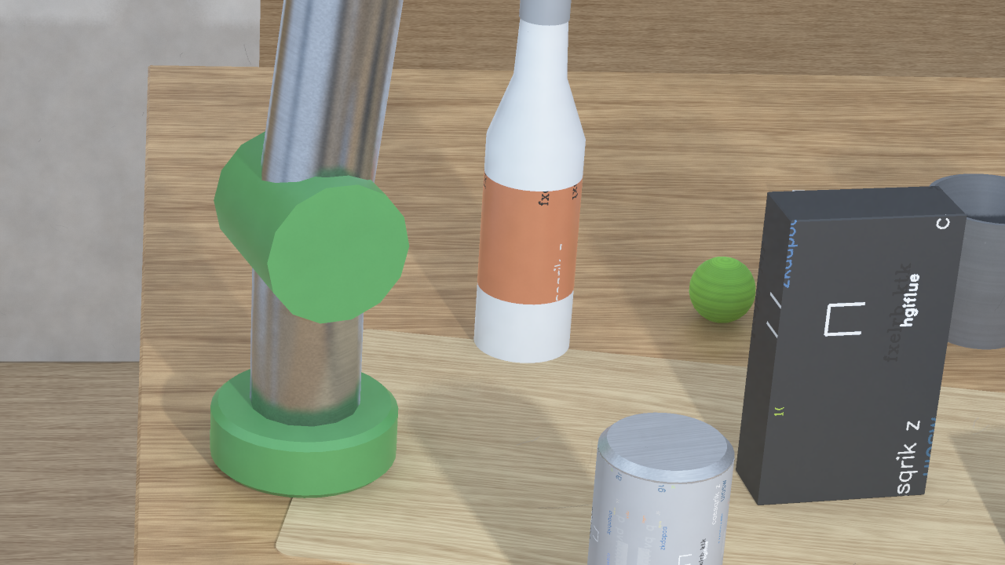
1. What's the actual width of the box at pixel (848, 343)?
0.4 feet
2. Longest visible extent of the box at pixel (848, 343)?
0.6 feet
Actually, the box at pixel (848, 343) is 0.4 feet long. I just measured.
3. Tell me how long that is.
0.4 feet
